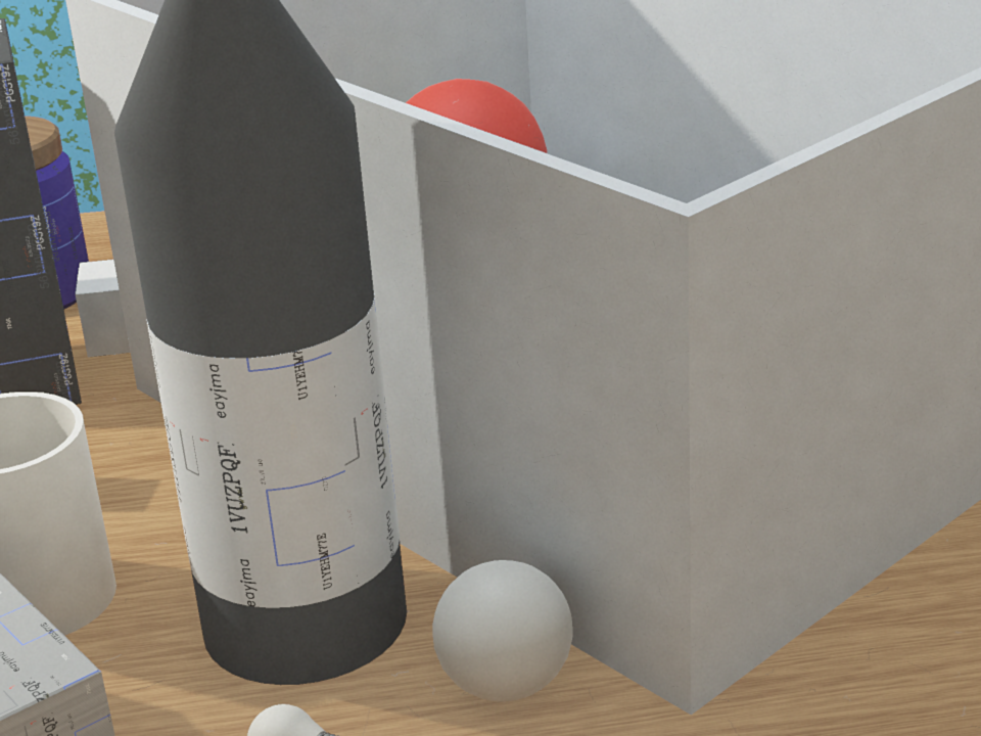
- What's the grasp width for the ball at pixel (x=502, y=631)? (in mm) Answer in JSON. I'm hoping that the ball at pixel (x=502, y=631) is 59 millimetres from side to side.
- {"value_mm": 55}
